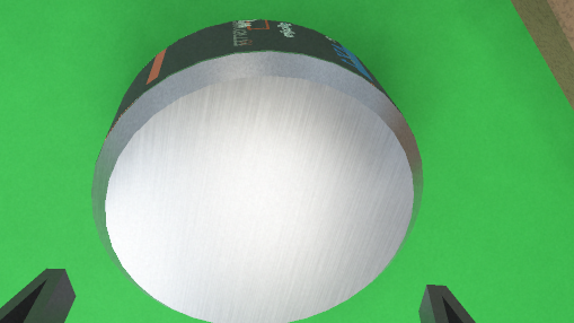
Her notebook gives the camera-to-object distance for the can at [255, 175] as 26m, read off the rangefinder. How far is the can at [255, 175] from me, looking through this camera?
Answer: It looks closer to 0.116m, so I'd double-check that 26m.
